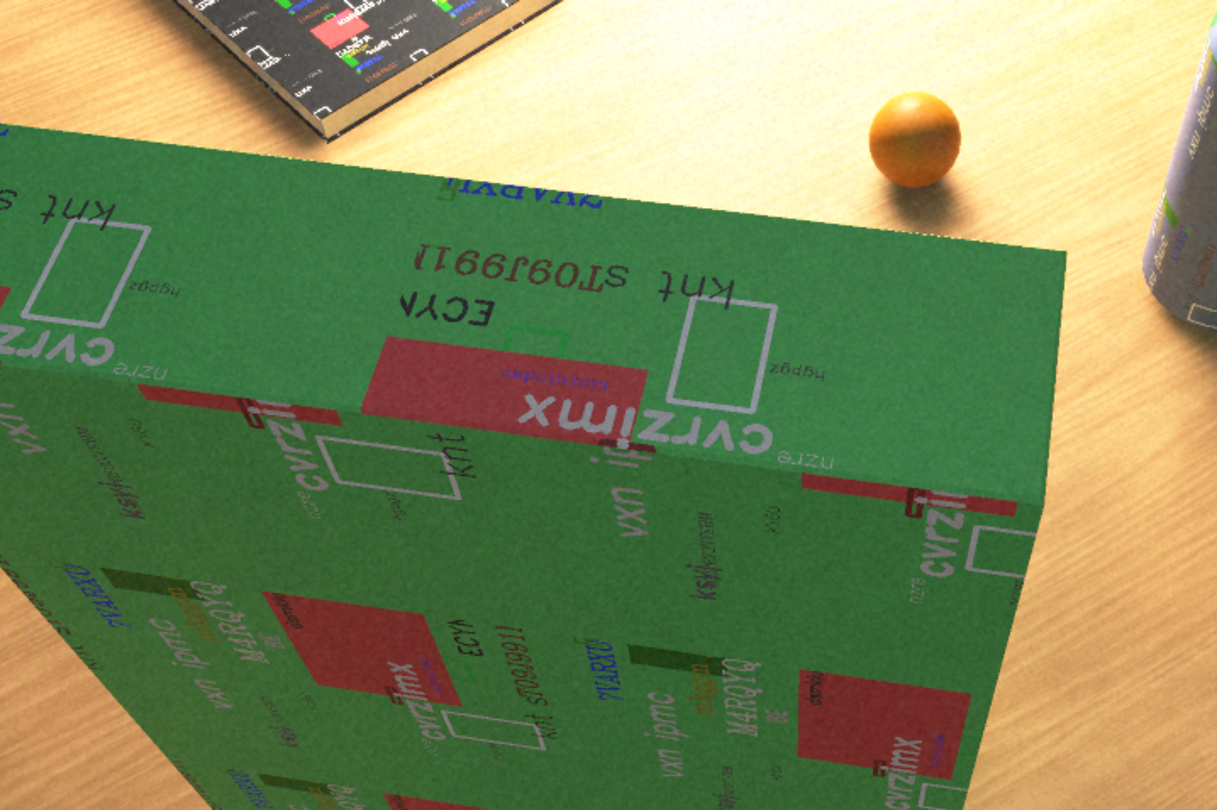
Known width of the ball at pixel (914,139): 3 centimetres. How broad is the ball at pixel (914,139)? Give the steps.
Physical span: about 3.0 cm (from the question)
So the width is 3.0 cm.
